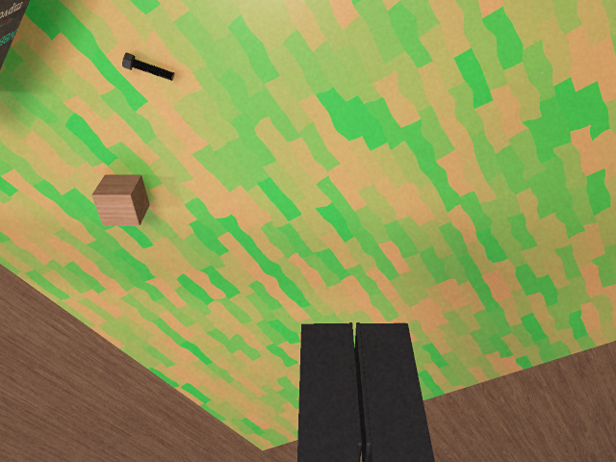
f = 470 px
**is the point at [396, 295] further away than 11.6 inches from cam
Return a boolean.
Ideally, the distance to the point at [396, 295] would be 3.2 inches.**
true

